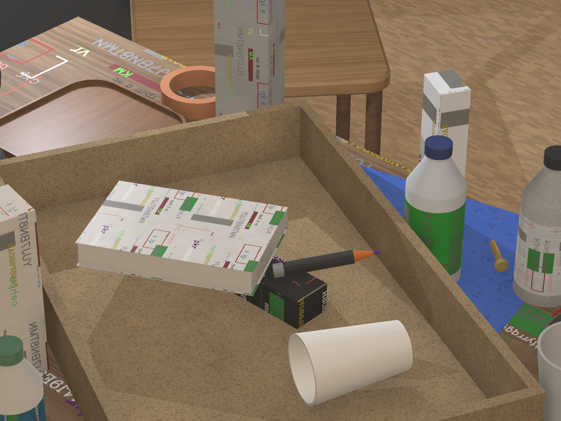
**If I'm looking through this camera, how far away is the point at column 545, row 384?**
around 6 feet

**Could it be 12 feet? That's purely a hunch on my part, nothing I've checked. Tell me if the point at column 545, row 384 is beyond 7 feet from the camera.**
no

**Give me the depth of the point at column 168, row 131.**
around 7 feet

